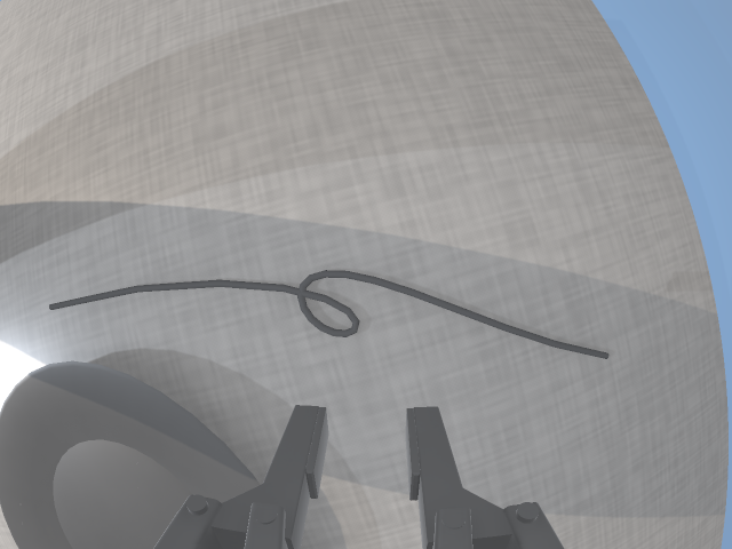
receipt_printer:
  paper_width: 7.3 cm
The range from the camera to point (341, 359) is 20.6 cm.
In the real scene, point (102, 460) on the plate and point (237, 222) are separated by 18.2 cm, point to point.
